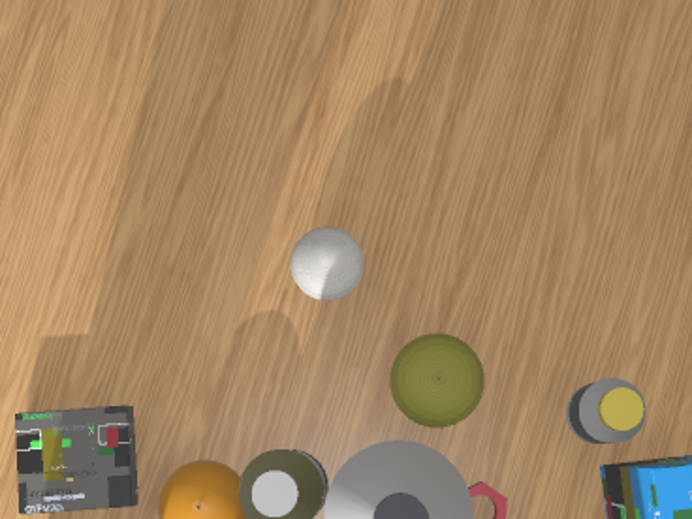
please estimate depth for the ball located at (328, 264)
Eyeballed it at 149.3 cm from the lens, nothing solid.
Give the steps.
Actual span ≈ 5.4 cm
Opposite edges: (292, 264), (363, 264)
Span in the image = 363 - 292 = 71 px
Focal length ≈ 1250 px
Distance from the camera = focal length × actual span / span in the image = 1250 × 5.4 / 71 = 95.1 cm
